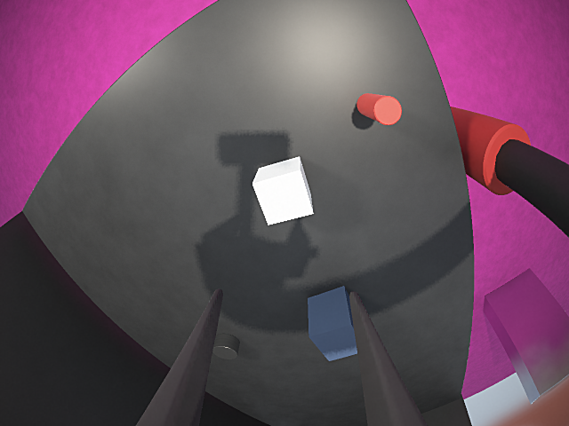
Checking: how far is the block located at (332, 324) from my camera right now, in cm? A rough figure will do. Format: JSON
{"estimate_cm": 29}
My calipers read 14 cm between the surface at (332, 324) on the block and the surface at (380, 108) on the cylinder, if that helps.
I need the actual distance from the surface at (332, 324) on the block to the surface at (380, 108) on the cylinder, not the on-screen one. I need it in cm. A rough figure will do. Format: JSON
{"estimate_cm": 14}
